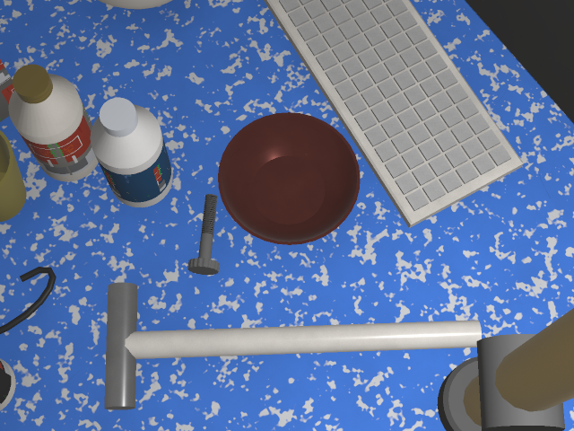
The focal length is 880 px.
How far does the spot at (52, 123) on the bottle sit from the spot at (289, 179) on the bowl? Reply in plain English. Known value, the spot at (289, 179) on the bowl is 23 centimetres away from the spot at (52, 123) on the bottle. 23 centimetres, as you mentioned.
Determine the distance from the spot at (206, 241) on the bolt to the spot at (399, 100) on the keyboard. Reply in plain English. I get 23.6 centimetres.
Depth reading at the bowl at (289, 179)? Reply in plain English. That's 85.1 centimetres.
